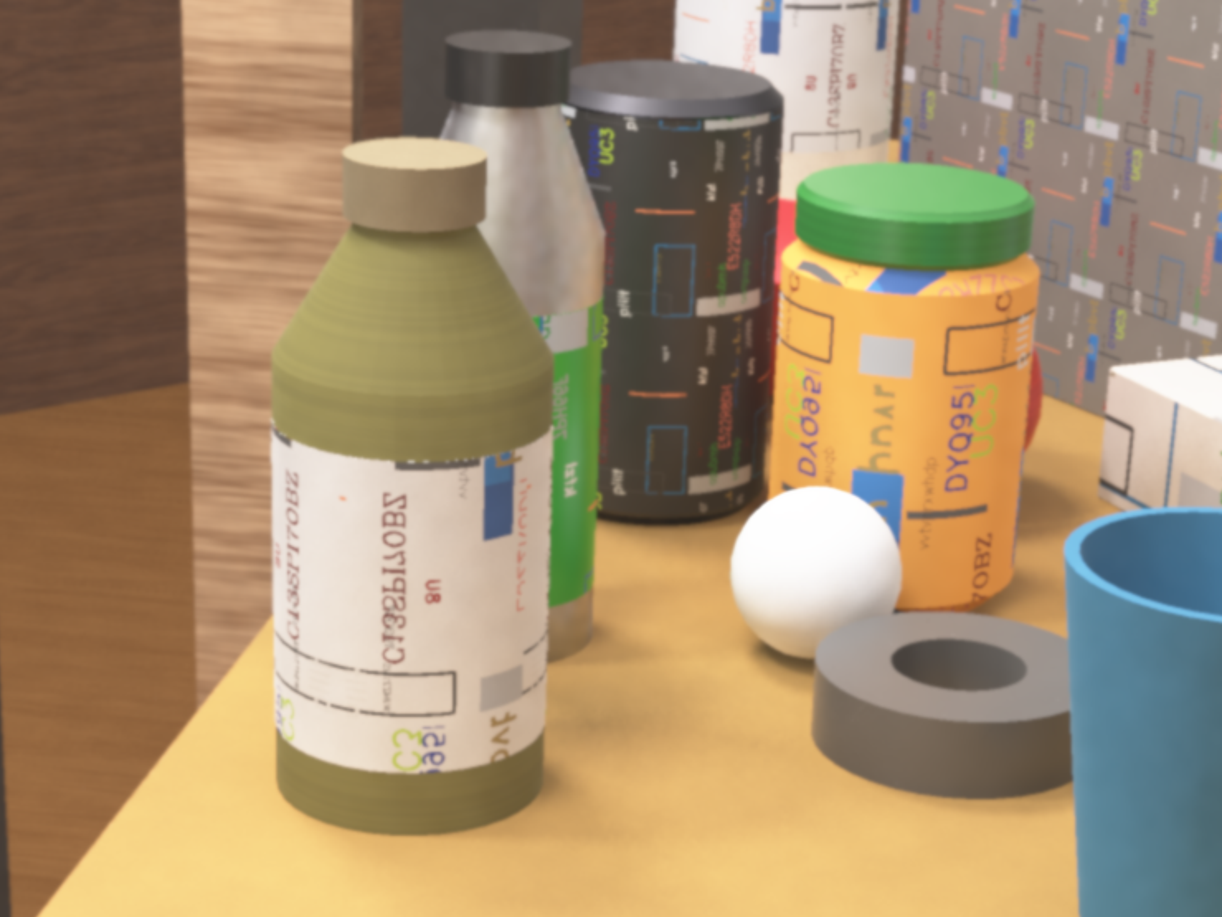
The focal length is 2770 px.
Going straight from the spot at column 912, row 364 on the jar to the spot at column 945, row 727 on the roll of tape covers 5 inches.
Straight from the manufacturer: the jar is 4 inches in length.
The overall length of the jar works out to 4 inches.
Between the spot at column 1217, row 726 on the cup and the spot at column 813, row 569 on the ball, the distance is 7 inches.
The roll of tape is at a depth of 25 inches.
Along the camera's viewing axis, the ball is 27 inches out.
